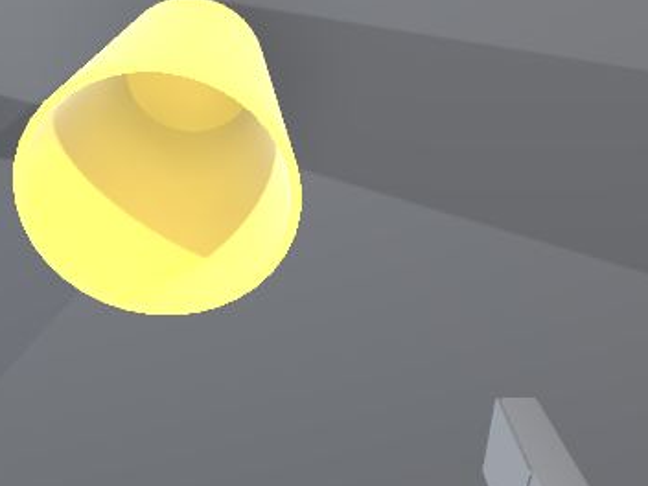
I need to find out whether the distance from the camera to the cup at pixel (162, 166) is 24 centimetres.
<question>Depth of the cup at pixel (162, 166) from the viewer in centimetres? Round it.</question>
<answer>32</answer>
